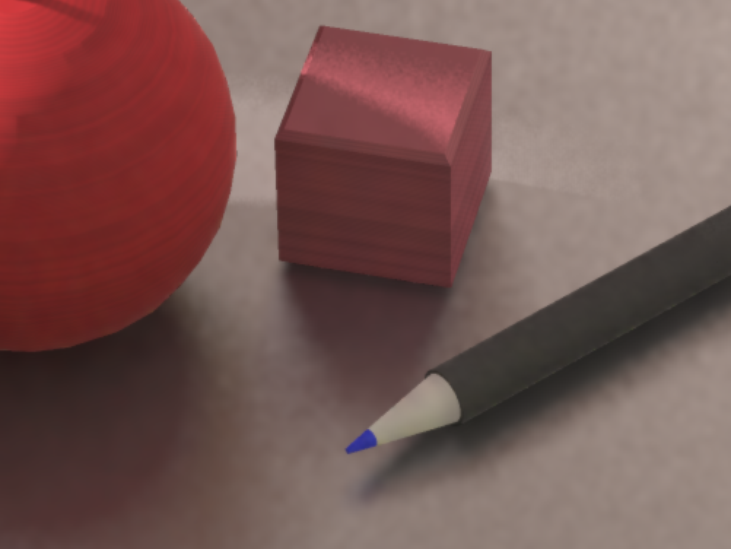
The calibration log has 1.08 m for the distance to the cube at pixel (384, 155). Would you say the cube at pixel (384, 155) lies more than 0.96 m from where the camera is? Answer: Yes
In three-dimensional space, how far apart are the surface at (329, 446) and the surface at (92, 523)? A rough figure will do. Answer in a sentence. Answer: Between the surface at (329, 446) and the surface at (92, 523), the distance is 0.05 m.
